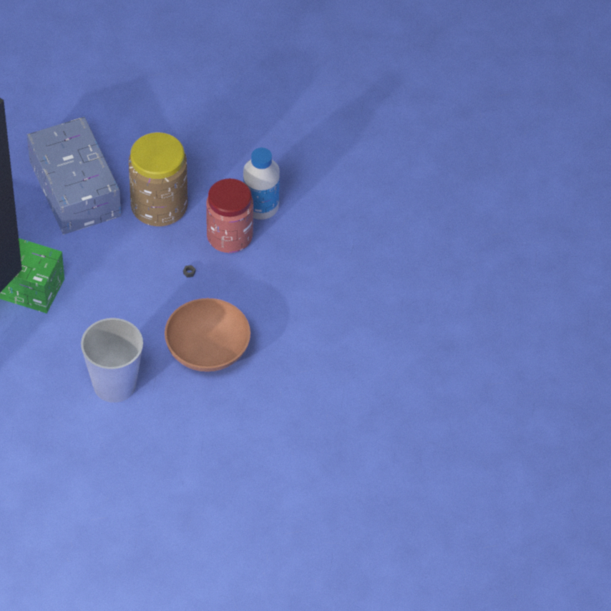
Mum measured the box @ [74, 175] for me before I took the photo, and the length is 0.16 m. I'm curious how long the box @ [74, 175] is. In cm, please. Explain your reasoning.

Actual span ~ 16.0 cm (given)
There's nothing to calculate: the length is 16.0 cm.
